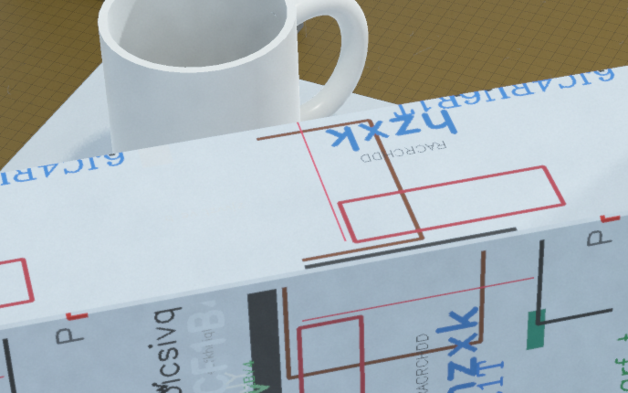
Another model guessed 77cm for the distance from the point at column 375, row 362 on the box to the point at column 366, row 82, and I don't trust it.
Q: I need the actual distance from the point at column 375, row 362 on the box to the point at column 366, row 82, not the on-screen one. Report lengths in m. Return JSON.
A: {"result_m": 1.642}
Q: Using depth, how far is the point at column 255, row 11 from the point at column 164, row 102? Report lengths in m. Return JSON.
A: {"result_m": 0.064}
